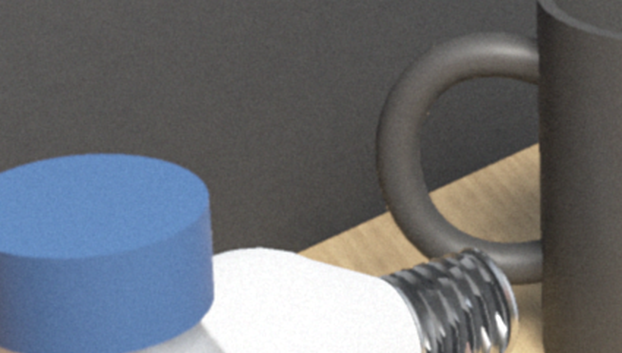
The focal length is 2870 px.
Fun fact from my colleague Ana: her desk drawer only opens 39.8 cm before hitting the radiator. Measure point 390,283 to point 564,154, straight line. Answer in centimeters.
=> Straight line: 5 cm.
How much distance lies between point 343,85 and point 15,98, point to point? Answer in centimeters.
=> approx 10.3 cm
